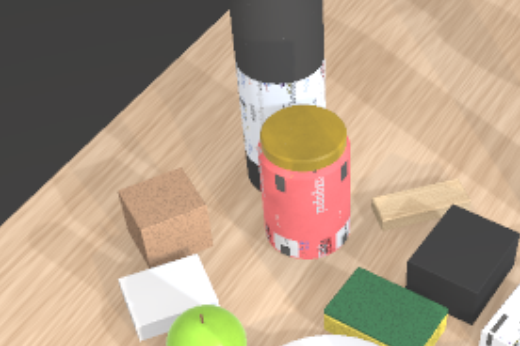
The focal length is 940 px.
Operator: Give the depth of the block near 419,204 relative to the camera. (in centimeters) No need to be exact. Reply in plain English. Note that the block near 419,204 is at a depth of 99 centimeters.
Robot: That's given as 99 centimeters.
